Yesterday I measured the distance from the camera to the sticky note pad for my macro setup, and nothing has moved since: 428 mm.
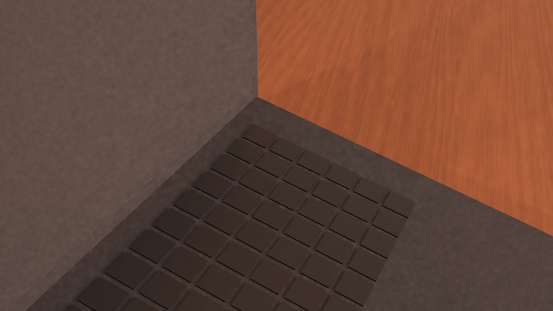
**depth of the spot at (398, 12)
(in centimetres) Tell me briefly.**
Roughly 61.7cm.

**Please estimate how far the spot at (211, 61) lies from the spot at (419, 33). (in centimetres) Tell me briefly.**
I get 28.2cm.

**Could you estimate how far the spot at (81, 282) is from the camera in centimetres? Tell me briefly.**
That's 29.6cm.

